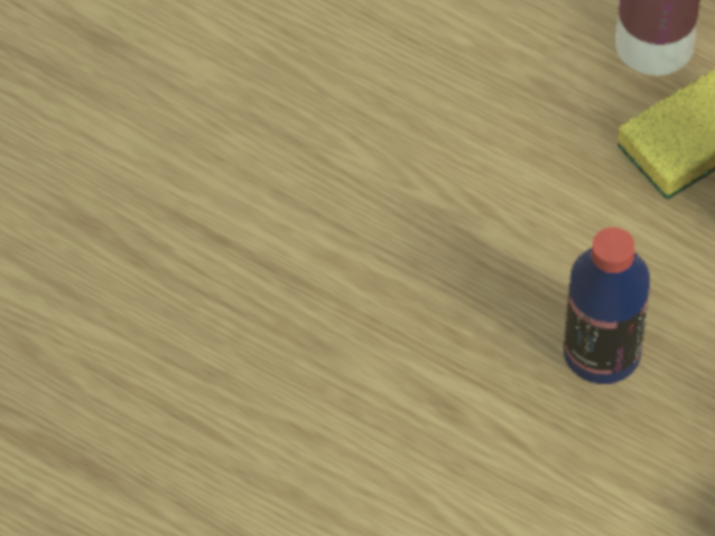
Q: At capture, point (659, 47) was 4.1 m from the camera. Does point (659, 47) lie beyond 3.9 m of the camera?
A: yes
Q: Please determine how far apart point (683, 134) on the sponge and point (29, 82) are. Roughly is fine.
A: ~0.6 m
